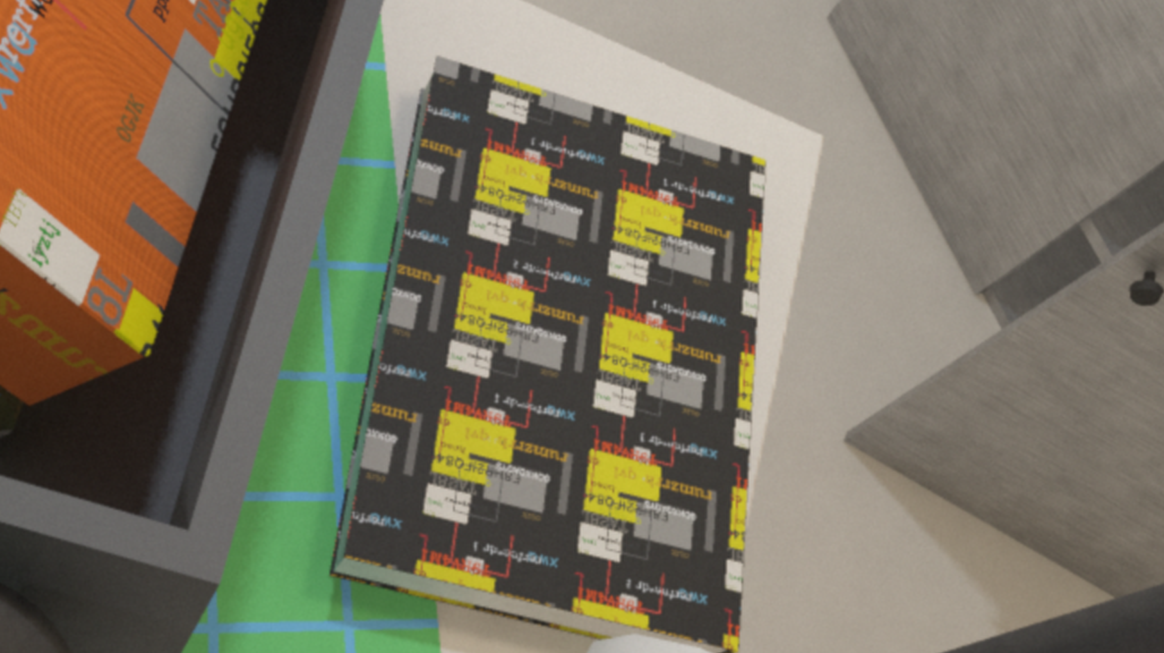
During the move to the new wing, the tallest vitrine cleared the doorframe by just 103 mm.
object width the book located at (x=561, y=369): 173 mm.
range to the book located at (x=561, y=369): 596 mm.
